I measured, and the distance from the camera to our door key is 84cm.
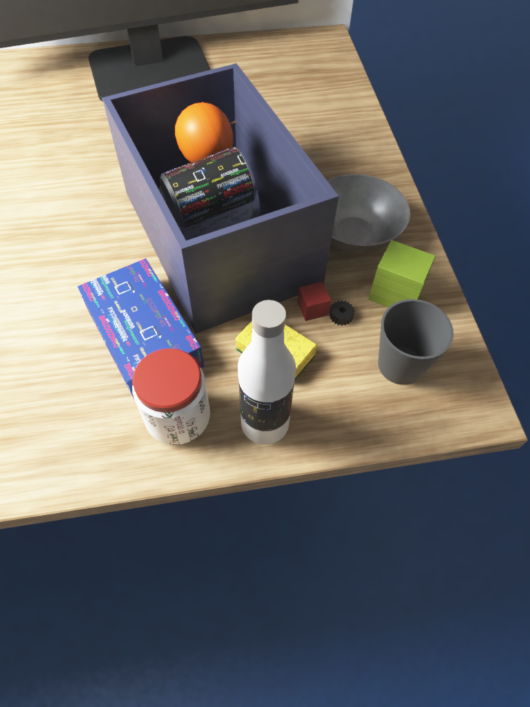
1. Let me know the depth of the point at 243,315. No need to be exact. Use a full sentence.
The distance between the lens and the point at 243,315 is 77cm.
